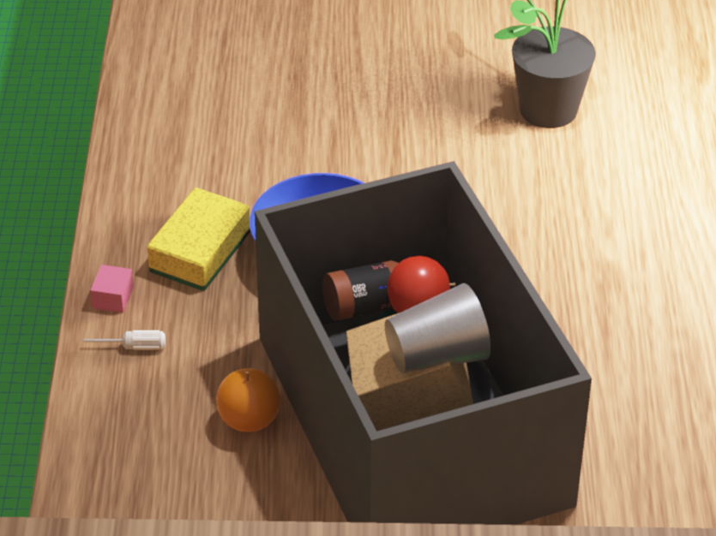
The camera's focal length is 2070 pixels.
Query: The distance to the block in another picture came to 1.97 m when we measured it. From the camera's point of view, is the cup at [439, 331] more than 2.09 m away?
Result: no
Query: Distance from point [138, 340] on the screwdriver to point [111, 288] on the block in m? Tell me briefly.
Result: Close to 0.07 m.
